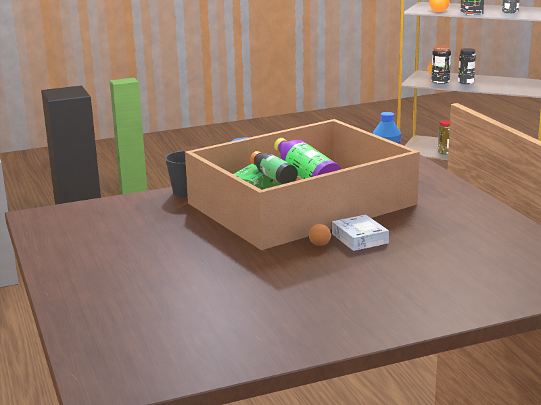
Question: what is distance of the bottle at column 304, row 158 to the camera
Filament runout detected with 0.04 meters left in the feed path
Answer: ~1.85 meters

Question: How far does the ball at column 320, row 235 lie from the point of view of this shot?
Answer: ~1.74 meters

